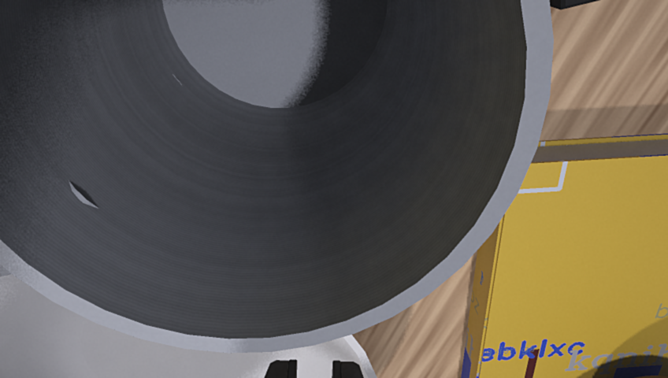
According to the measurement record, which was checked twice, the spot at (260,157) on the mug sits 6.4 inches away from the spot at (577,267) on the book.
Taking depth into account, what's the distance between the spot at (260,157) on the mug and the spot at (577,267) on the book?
6.4 inches

